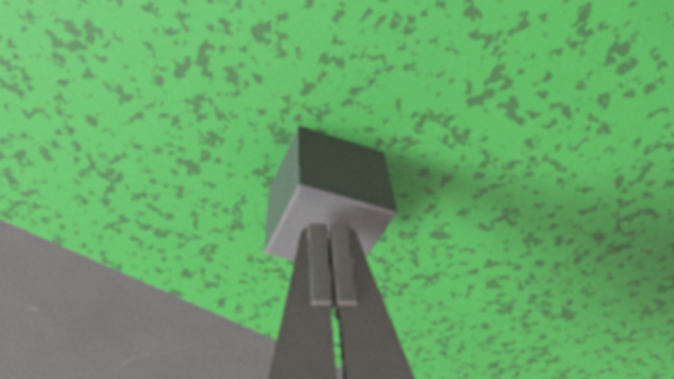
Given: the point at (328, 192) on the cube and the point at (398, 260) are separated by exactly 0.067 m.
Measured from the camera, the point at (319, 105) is 0.137 m away.
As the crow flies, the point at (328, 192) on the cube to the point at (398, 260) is 0.067 m.
